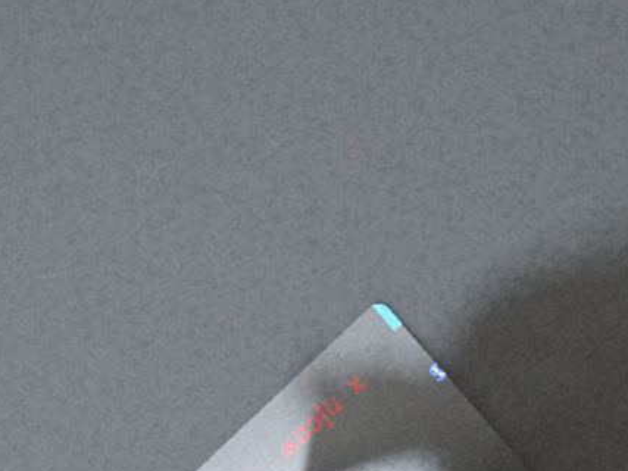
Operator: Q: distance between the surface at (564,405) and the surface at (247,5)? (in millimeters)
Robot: roughly 124 millimetres
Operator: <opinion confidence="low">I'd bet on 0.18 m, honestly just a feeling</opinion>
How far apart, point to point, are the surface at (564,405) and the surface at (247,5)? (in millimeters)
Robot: 124 millimetres or so.
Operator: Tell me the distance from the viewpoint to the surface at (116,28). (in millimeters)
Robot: 224 millimetres.
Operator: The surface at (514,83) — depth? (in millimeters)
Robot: Around 185 millimetres.
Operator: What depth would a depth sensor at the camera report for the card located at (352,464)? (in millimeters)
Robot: It's roughly 188 millimetres from the lens.
